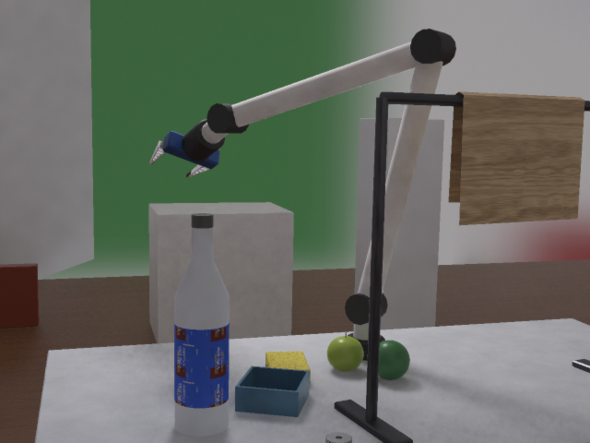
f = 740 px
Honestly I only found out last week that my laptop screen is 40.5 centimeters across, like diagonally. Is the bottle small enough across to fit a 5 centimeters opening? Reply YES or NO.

NO

